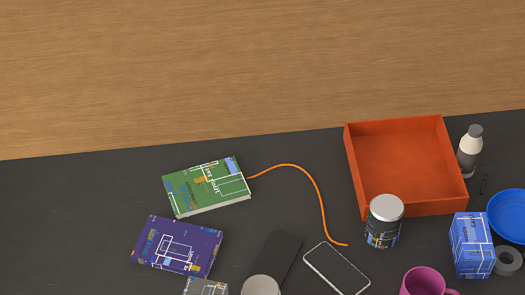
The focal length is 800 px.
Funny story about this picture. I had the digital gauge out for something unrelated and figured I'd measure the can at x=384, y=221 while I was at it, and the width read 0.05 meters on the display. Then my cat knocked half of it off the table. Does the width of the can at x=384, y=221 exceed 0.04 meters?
yes
